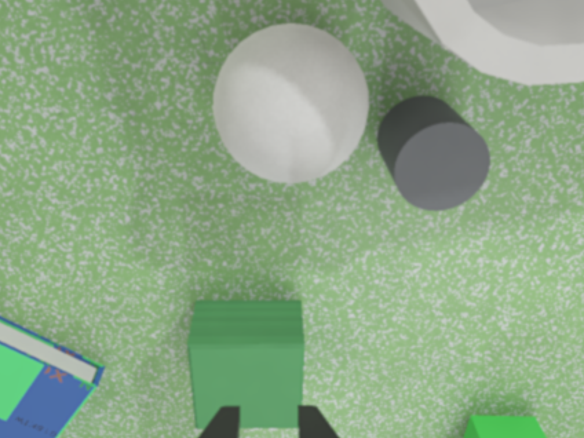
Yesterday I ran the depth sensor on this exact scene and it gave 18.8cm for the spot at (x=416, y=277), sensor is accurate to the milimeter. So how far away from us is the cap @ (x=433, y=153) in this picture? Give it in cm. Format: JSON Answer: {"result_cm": 13.8}
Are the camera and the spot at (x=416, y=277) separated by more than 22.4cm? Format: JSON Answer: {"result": false}
